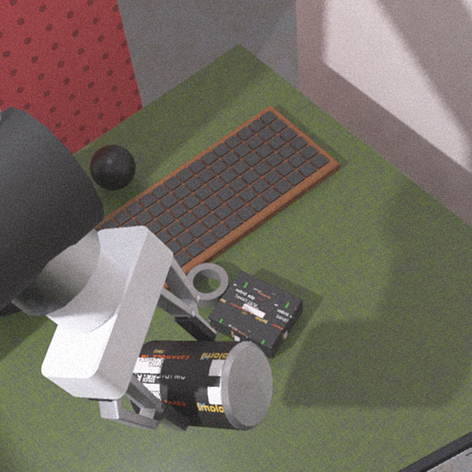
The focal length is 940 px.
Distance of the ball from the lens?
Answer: ~1.126 meters
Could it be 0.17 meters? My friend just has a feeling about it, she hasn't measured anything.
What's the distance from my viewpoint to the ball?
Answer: ~1.126 meters
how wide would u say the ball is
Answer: ~0.055 meters
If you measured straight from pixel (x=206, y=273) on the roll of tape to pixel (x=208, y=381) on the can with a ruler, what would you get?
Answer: ~0.315 meters
